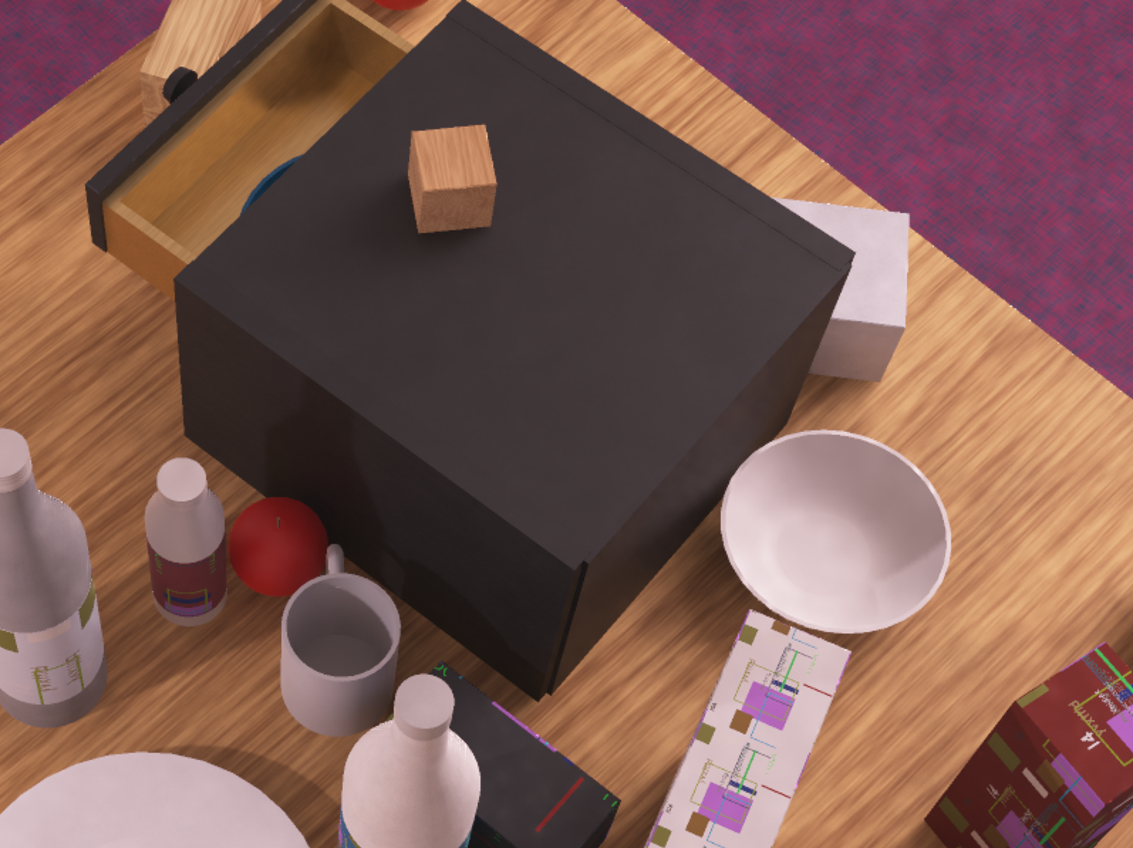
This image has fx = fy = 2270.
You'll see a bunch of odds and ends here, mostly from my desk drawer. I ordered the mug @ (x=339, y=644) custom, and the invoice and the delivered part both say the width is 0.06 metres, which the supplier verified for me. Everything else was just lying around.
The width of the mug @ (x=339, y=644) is 0.06 metres.
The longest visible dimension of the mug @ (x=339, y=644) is 0.1 metres.
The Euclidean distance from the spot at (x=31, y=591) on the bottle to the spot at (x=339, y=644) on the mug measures 0.21 metres.
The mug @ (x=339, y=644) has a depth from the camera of 1.18 metres.
